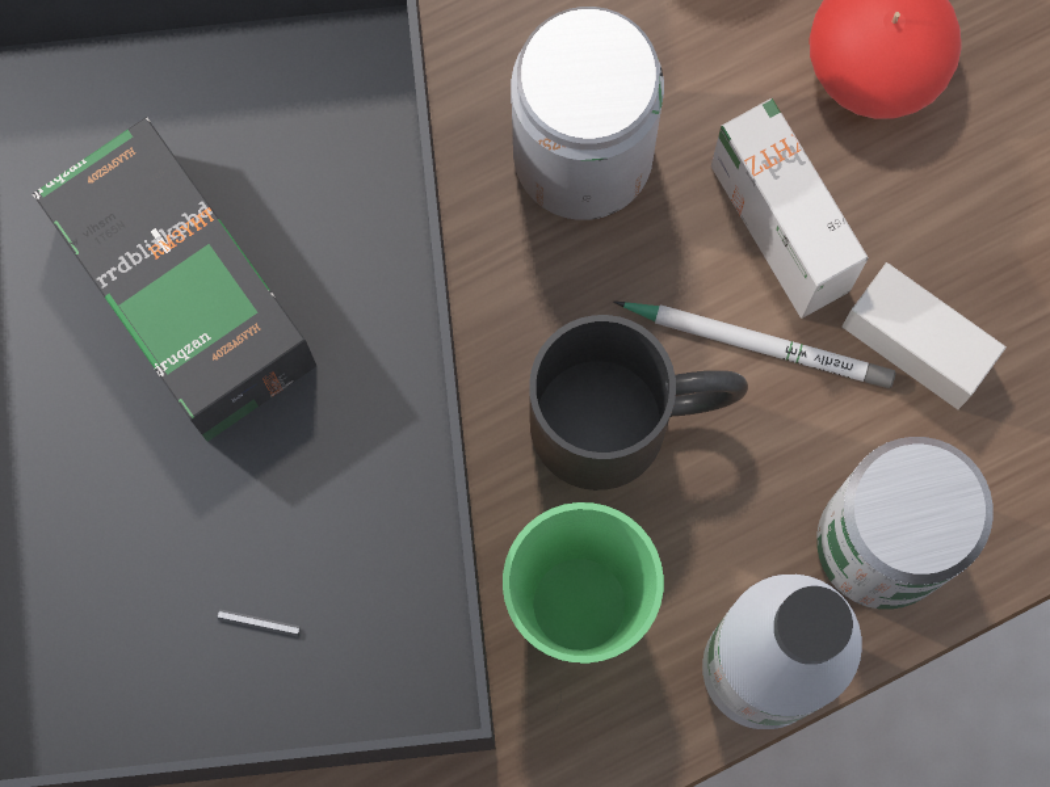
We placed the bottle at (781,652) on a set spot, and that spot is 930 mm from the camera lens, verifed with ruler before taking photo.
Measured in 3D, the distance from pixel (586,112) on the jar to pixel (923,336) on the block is 183 mm.
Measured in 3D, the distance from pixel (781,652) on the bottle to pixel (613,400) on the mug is 224 mm.
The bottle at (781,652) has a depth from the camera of 930 mm.
